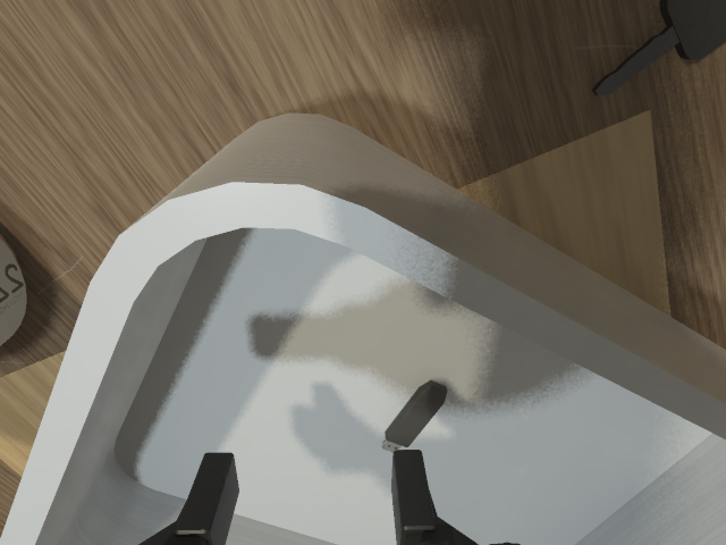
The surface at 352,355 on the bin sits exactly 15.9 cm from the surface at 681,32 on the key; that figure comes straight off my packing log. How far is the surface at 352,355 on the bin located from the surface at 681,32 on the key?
It comes to 15.9 cm.
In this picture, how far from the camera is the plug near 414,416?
19.5 cm from the camera.
